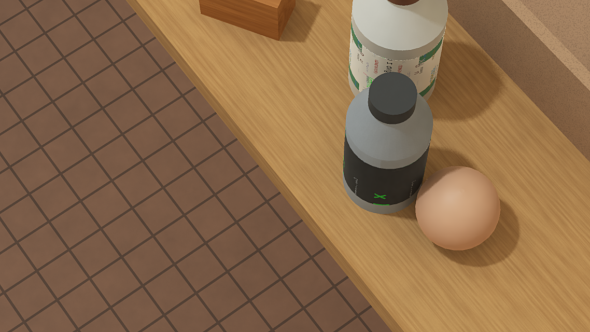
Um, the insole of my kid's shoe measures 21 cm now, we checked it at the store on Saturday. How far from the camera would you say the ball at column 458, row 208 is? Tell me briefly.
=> About 86.3 cm from the camera.
